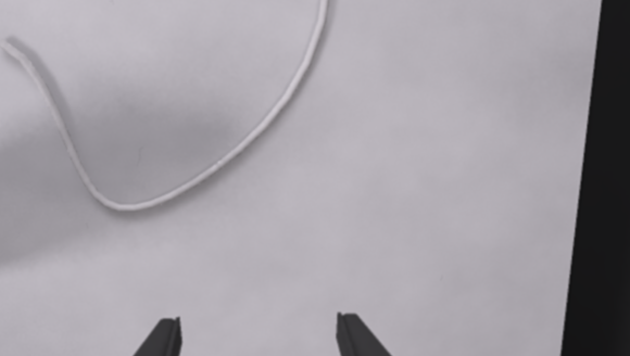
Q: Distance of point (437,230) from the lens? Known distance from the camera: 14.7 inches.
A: 14.7 inches
